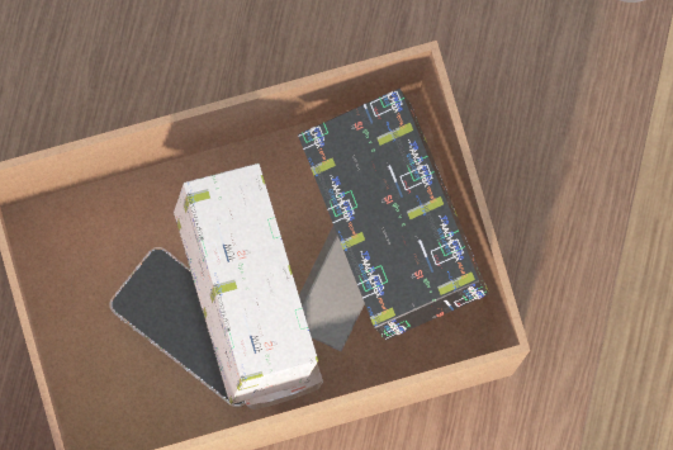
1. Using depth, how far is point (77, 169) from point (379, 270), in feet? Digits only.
0.9
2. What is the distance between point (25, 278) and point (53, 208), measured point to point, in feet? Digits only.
0.2
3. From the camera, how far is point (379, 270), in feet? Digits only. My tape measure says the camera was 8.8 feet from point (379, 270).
8.8
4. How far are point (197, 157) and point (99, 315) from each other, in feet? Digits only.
0.5
